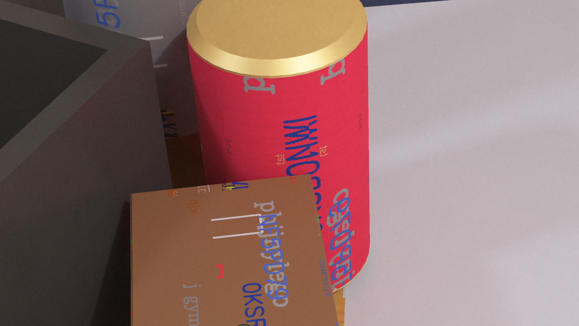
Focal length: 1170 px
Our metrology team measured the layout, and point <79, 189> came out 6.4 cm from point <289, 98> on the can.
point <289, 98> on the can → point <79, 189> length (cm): 6.4
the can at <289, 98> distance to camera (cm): 32.9
